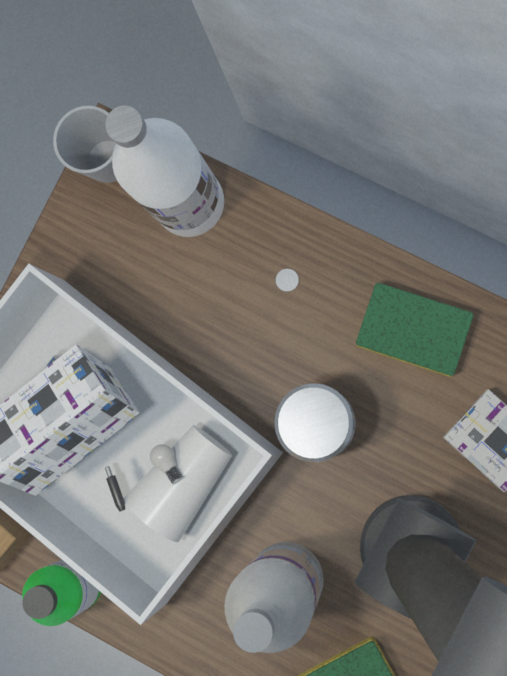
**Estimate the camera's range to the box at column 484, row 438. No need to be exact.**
1.09 meters

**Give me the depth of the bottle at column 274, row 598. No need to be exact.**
0.9 meters

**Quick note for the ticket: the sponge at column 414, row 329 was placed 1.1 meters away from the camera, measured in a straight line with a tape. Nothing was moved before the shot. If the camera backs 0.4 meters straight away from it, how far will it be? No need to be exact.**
1.5 meters

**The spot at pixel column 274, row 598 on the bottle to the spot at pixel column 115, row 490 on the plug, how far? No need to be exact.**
0.25 meters

